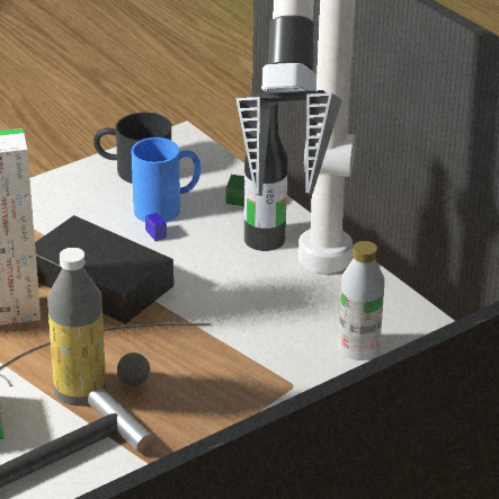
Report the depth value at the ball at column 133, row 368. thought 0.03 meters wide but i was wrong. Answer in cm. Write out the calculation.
Actual size ≈ 4.0 cm
Edge pixels: (117, 369), (149, 369)
Size in pixels = 149 − 117 = 32 px
Focal length ≈ 1670 px
Distance = focal length × actual size ÷ size in pixels = 1670 × 4.0 ÷ 32 = 208.8 cm
